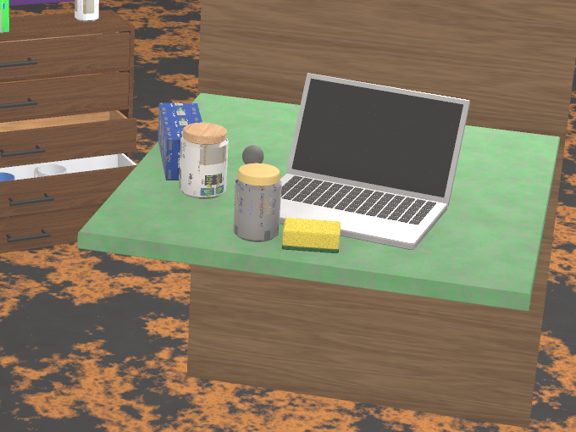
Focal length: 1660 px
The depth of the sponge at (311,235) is 2.66 m.
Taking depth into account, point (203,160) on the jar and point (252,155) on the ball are 0.18 m apart.
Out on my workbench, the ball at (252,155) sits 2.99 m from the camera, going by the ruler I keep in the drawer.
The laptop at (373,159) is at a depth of 2.92 m.
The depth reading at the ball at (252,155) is 2.99 m.
